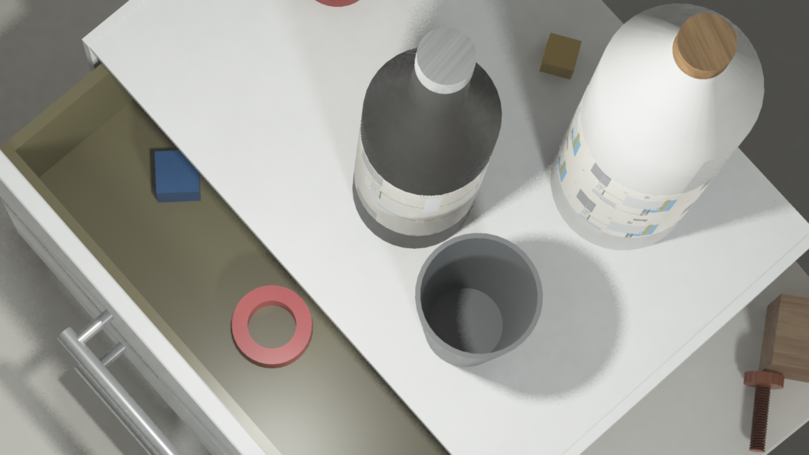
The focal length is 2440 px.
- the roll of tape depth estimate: 1.6 metres
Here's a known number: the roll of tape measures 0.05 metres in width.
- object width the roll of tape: 0.05 metres
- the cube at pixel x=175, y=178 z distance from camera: 1.54 metres
